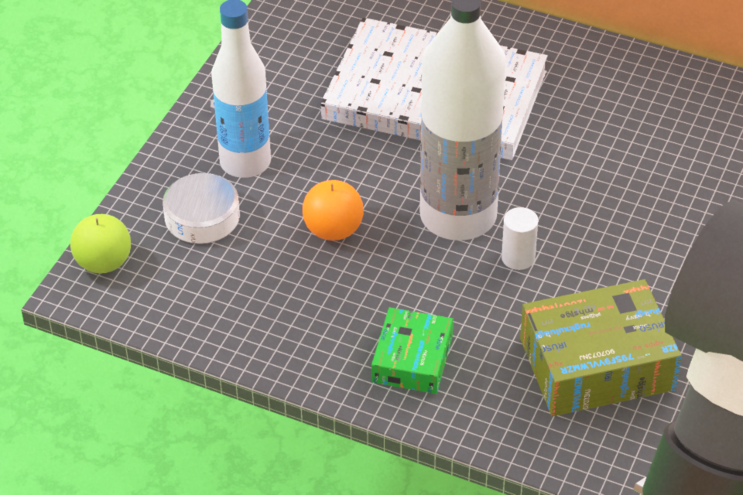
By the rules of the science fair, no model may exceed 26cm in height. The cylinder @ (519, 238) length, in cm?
7cm
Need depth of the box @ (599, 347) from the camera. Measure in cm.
200cm
